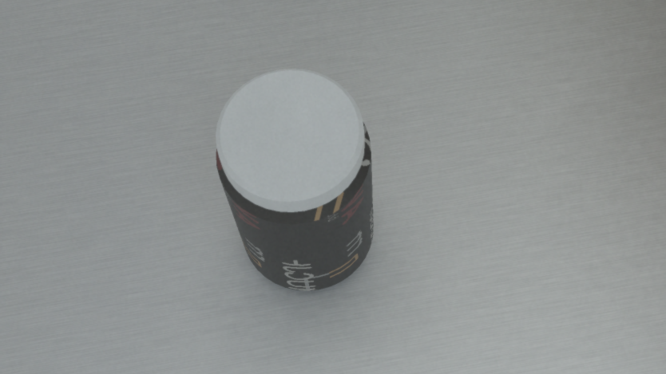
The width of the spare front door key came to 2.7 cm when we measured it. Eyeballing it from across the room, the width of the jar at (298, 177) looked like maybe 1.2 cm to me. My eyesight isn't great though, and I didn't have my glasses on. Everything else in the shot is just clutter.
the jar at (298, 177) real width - 6.3 cm
